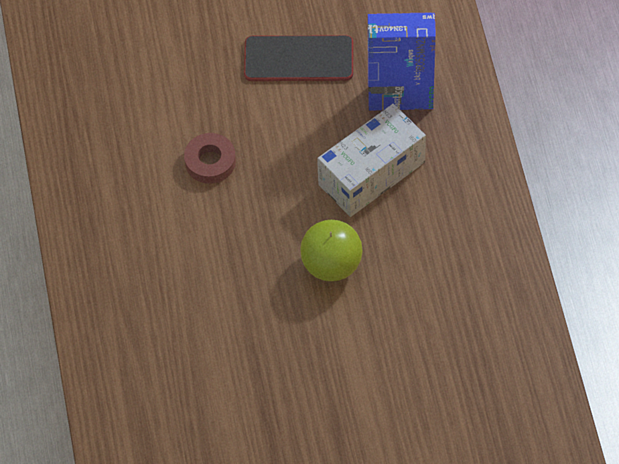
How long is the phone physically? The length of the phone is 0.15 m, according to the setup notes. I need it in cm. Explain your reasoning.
Physical span = 15.0 cm, as given
Answer: 15.0 cm
